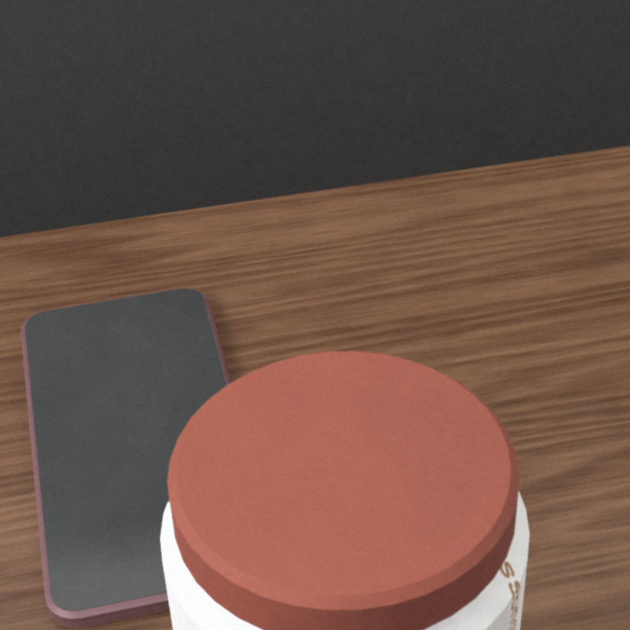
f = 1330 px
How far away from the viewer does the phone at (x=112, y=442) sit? Depth: 48.8 centimeters.
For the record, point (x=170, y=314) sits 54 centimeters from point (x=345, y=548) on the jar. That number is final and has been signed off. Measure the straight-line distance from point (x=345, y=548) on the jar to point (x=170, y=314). Based on your figure, 54 centimeters.
